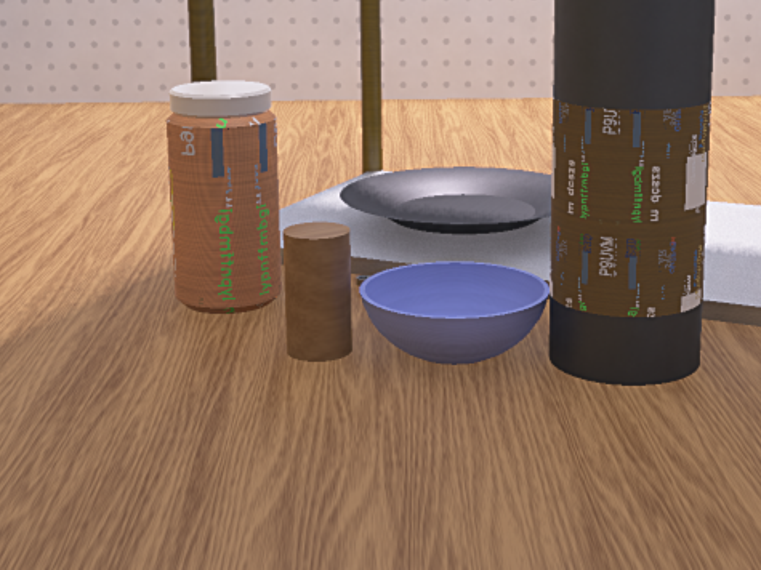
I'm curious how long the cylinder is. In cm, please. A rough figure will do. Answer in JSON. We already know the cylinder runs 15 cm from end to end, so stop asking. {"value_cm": 15}
